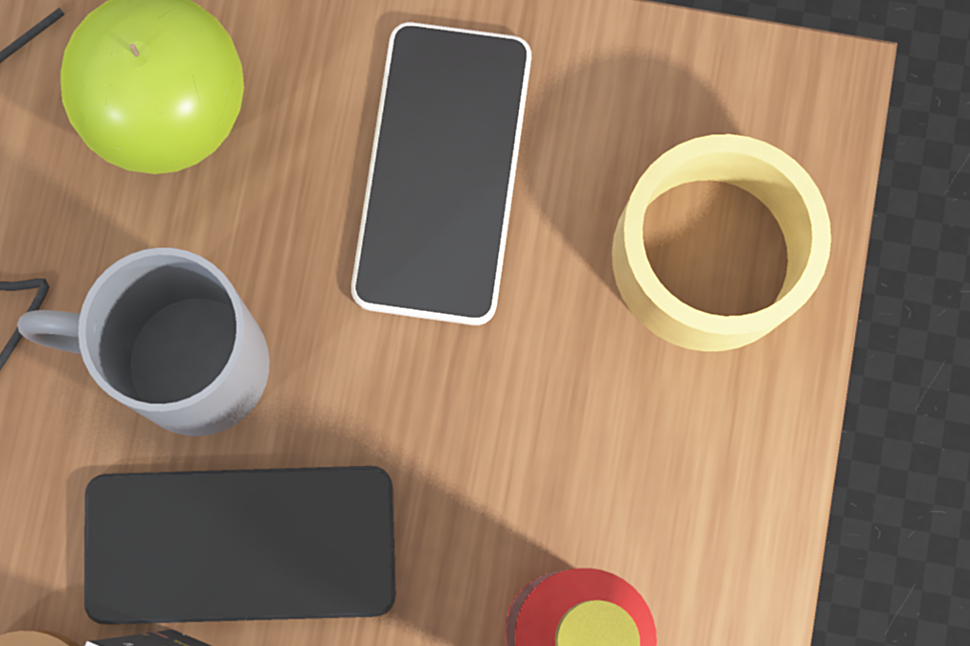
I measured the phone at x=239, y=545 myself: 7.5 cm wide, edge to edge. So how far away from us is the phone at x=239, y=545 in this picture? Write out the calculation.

True size = 7.5 cm (your figure)
Opposite edges: (236, 470), (240, 620)
Size in the image = sqrt((240 - 236)^2 + (620 - 470)^2) = 150 px
Focal length ≈ 1520 px
Depth = focal length * true size / size in the image = 1520 * 7.5 / 150 = 76.0 cm
